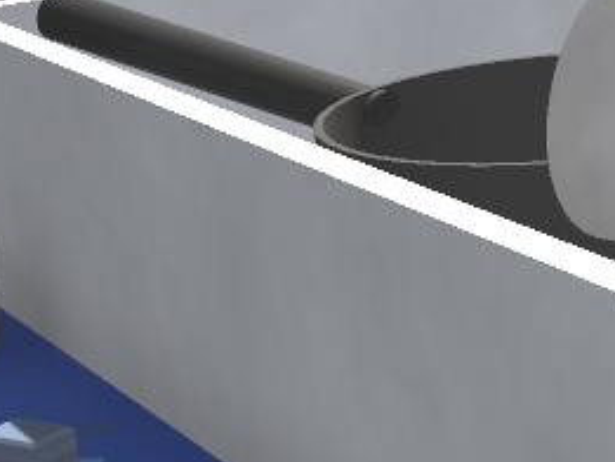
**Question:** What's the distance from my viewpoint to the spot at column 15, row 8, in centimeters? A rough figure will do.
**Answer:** Approx. 106 centimeters

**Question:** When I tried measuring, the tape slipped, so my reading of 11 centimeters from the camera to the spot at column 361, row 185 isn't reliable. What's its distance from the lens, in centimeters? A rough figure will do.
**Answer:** Approx. 71 centimeters

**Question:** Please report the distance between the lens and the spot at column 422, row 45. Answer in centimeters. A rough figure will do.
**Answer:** Approx. 115 centimeters

